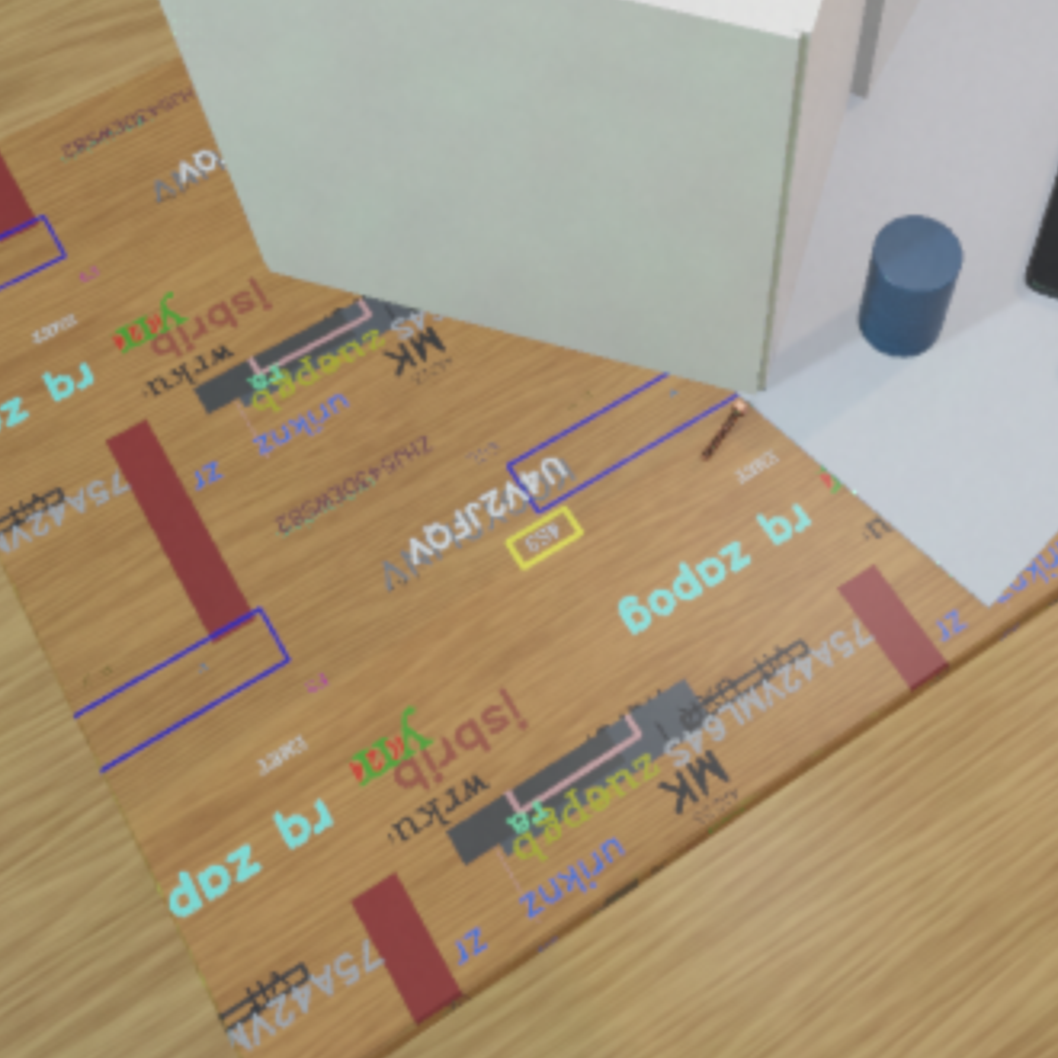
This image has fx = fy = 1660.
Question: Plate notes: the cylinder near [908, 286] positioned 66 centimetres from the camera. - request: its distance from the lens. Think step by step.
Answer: Distance = 66.0 cm (given)
No estimate is needed, so the answer is 66.0 cm.
